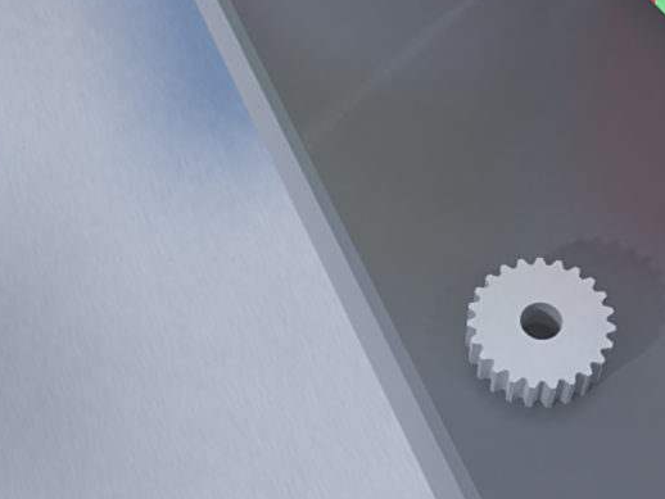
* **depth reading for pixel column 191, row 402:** 0.931 m
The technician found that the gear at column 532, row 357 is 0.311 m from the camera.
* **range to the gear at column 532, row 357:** 0.311 m
